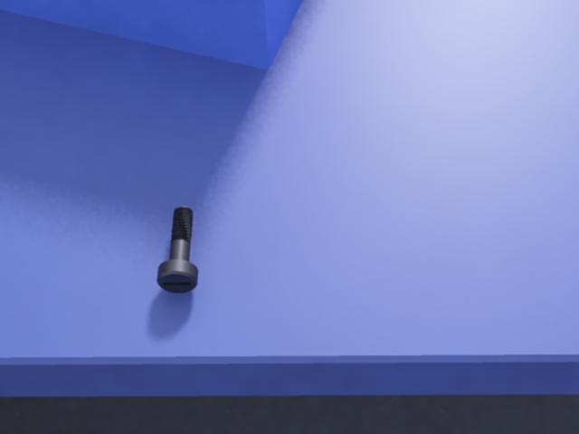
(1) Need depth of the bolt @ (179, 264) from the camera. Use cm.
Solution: 35 centimetres
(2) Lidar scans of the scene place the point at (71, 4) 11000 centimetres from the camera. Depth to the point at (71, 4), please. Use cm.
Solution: Roughly 43.9 centimetres. The 11000 centimetres figure must have the wrong number or unit.
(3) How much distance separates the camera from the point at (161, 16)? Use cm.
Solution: 42.6 centimetres
